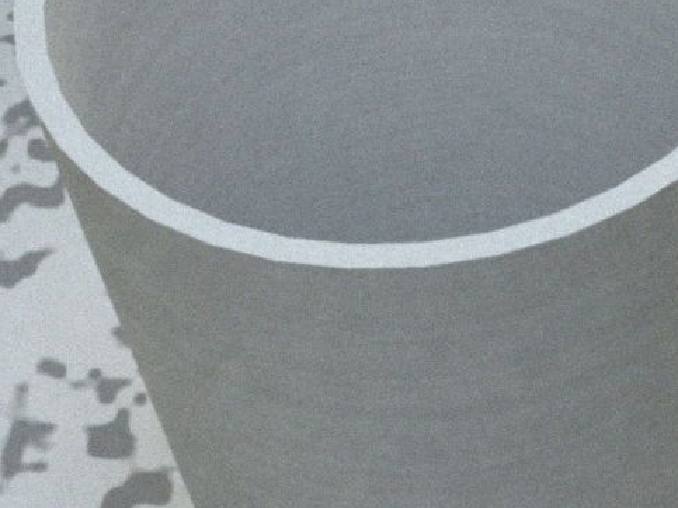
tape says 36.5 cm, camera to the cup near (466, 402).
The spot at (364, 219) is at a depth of 43.9 cm.
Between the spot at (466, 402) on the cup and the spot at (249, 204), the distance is 6.9 cm.
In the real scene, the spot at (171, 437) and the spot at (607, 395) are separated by 5.3 cm, point to point.
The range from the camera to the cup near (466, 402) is 36.5 cm.
